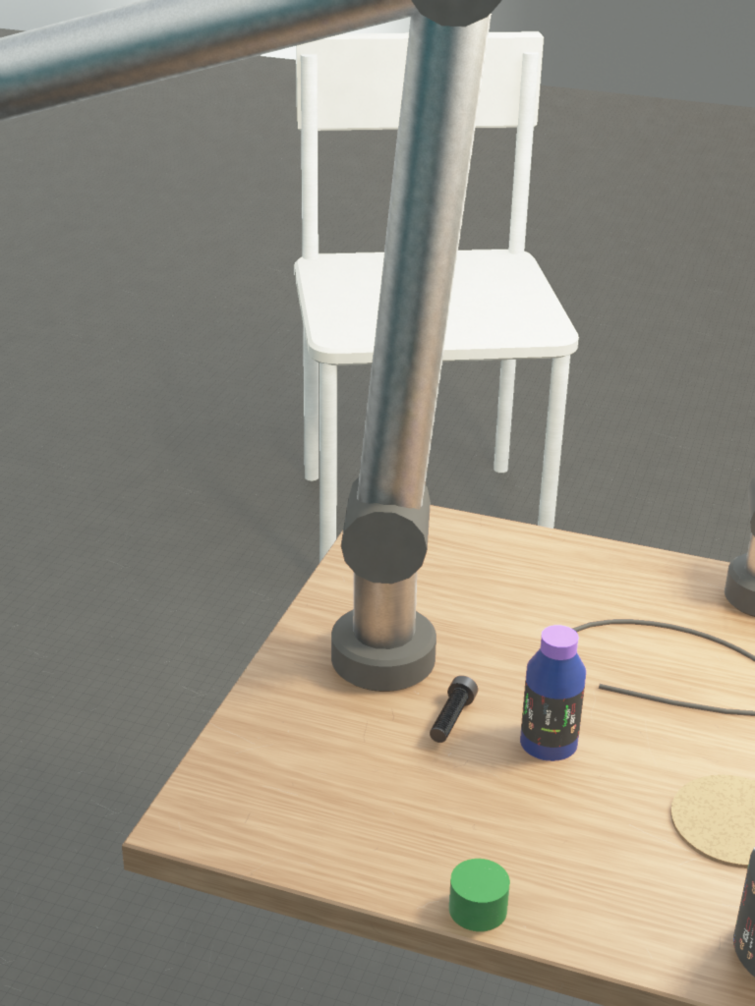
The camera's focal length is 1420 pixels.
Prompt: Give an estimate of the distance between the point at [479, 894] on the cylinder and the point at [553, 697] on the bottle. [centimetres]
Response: 19.6 centimeters

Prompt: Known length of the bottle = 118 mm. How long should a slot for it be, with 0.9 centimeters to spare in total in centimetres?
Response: 12.7 centimeters

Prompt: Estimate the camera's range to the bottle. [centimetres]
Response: 115.7 centimeters

